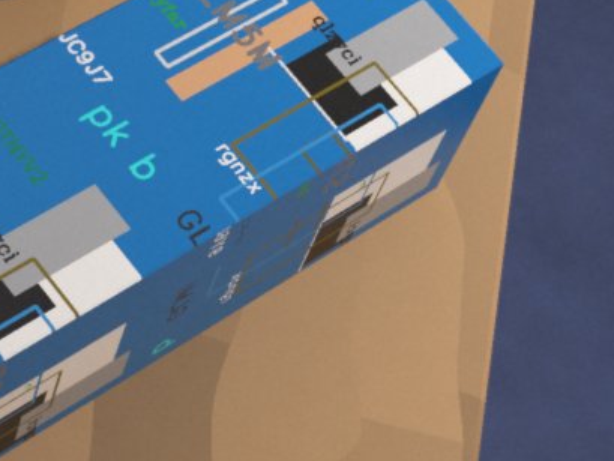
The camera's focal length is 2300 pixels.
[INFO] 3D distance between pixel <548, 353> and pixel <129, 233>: 1232 millimeters
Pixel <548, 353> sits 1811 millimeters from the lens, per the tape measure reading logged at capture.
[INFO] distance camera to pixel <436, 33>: 661 millimeters
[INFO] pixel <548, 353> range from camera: 1811 millimeters
